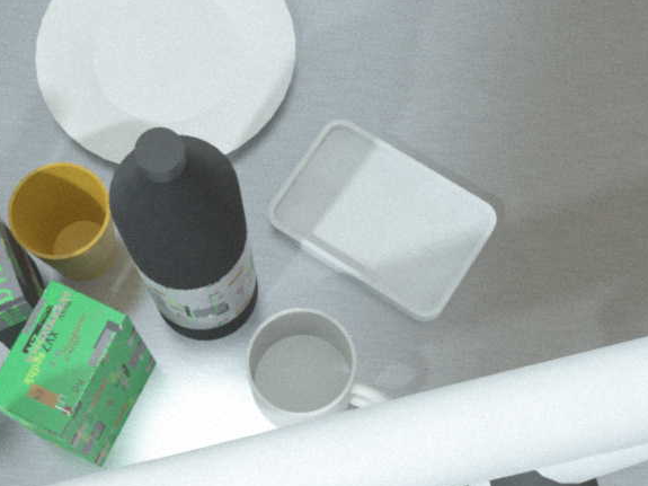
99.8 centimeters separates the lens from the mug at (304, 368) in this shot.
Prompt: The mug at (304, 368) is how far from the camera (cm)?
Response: 99.8 centimeters

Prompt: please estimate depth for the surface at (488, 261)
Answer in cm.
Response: 103.1 centimeters

